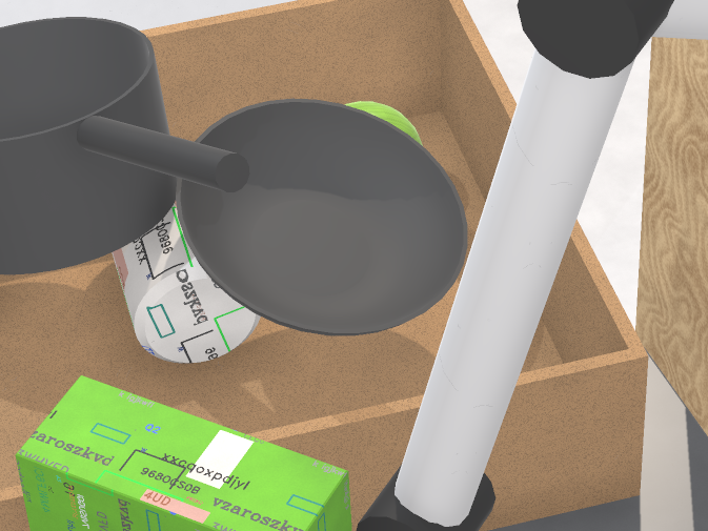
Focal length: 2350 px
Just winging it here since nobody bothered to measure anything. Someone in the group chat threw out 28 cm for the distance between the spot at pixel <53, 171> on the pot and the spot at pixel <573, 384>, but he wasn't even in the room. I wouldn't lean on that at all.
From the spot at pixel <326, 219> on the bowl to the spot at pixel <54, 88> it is 21 cm.
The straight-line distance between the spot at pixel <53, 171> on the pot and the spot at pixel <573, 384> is 34 cm.
